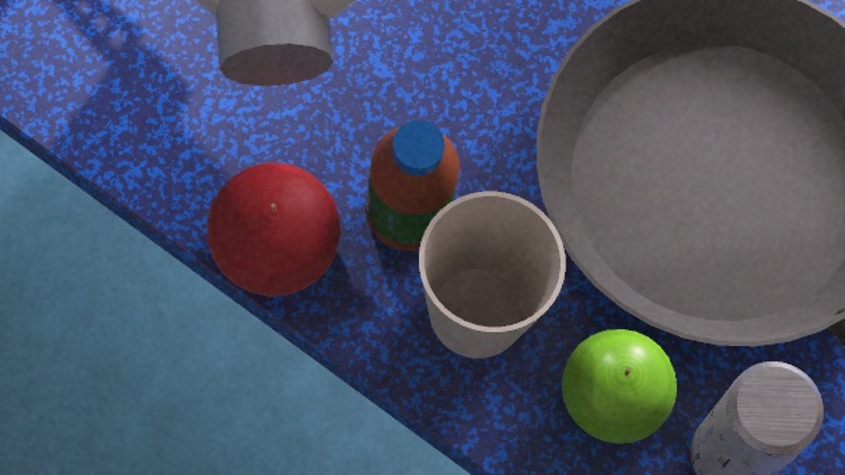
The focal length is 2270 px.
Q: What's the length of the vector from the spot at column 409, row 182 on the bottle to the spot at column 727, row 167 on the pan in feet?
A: around 0.8 ft
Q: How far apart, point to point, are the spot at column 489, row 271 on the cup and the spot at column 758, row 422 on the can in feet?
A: around 0.7 ft
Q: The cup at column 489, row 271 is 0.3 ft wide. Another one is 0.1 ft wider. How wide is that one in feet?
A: 0.4 ft
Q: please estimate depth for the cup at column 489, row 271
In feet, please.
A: around 4.7 ft
